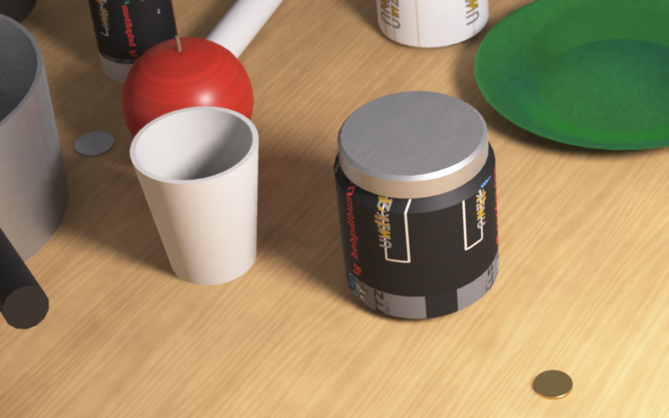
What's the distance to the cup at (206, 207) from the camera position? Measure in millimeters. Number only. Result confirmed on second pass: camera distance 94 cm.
940
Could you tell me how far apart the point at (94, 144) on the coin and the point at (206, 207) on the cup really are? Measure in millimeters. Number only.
186
